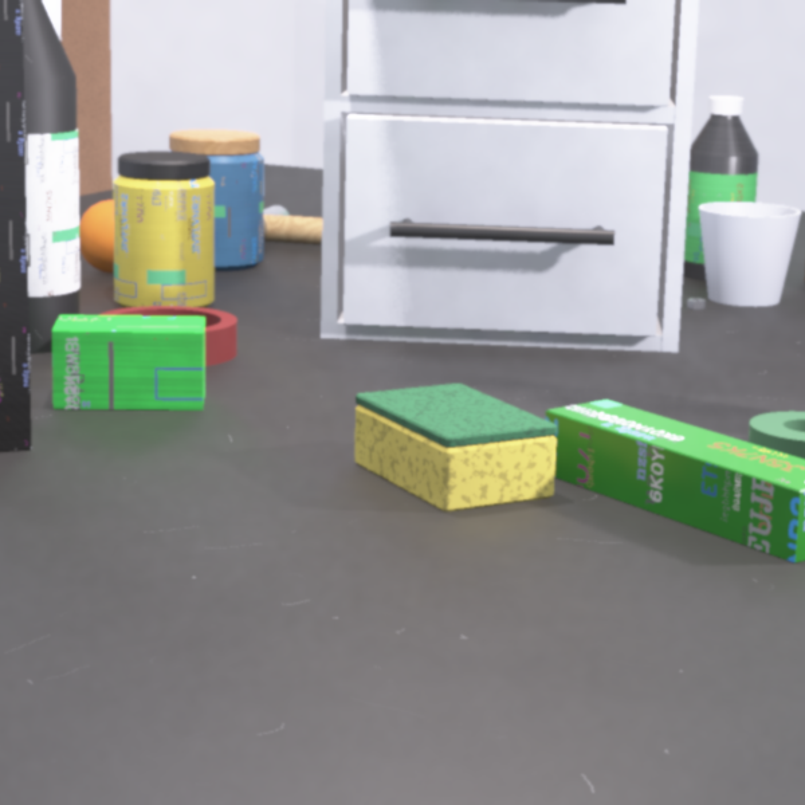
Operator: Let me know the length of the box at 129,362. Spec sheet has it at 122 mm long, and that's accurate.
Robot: 122 mm
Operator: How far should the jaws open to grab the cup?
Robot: 92 mm
